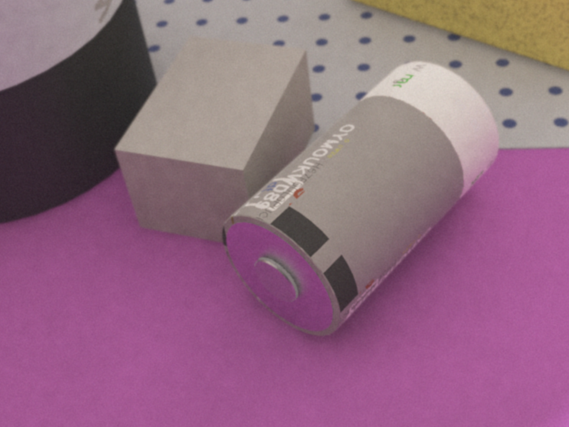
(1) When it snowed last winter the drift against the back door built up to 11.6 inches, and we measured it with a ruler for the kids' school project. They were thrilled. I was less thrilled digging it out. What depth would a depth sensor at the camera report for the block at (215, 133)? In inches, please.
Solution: Along the camera's viewing axis, the block at (215, 133) is 8.3 inches out.
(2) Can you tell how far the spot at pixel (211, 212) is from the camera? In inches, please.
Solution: The distance between the lens and the spot at pixel (211, 212) is 8.5 inches.
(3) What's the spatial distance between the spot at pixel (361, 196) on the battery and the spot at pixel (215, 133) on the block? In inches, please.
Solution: The 3D distance between the spot at pixel (361, 196) on the battery and the spot at pixel (215, 133) on the block comes to 1.7 inches.
